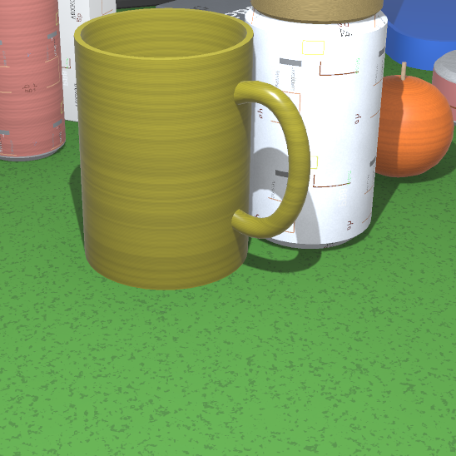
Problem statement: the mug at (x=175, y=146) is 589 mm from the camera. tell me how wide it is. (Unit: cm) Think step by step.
Depth = 58.9 cm (your figure)
Edges: (80, 153), (308, 141)
Span in the image = sqrt((308 - 80)**2 + (153 - 141)**2) = 228 px
Focal length ~ 1000 px
Actual span = depth * span in the image / focal length = 58.9 * 228 / 1000 = 13.4 cm
